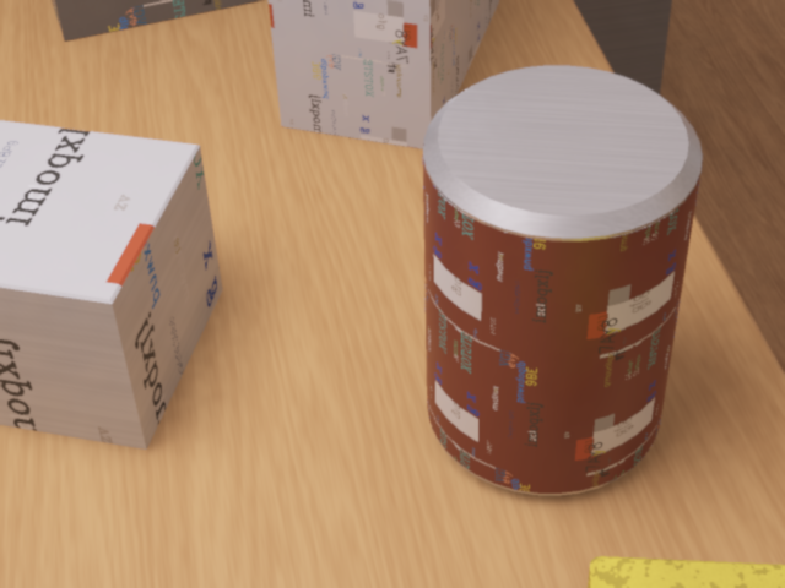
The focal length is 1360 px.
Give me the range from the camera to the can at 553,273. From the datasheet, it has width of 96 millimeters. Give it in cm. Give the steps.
True size ~ 9.6 cm (your figure)
Opposite edges: (425, 280), (682, 280)
Apparent size = 682 - 425 = 257 px
Distance = focal length * true size / apparent size = 1360 * 9.6 / 257 = 50.8 cm
